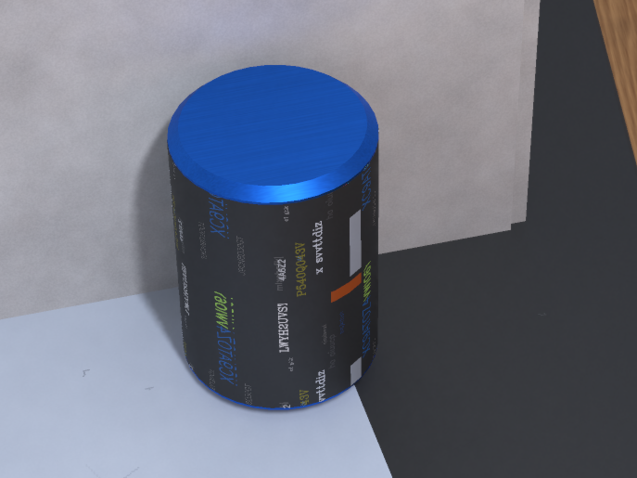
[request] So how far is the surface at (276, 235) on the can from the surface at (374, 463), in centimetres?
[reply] 10cm
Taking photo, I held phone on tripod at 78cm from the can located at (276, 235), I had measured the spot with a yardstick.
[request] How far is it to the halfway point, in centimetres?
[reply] 39cm
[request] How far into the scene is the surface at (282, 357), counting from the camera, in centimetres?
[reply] 82cm
